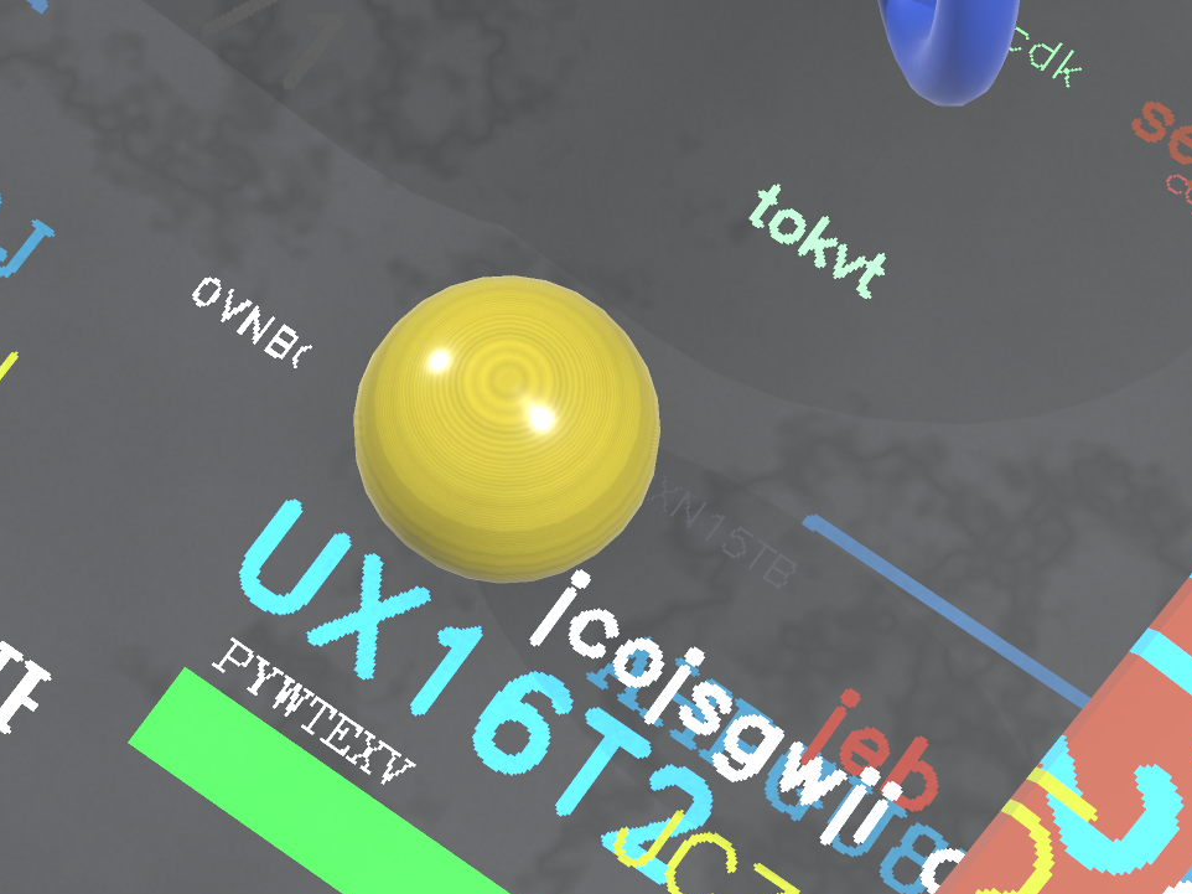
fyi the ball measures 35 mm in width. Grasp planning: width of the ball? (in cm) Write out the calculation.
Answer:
Real size = 3.5 cm (your figure)
Answer: 3.5 cm
